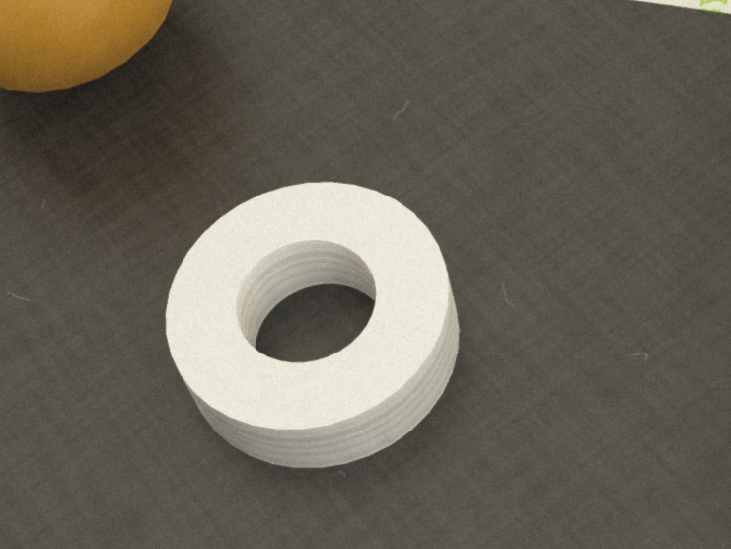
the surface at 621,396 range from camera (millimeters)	359
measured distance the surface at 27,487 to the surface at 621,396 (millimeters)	136
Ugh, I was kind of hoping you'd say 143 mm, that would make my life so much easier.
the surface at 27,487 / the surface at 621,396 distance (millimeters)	136
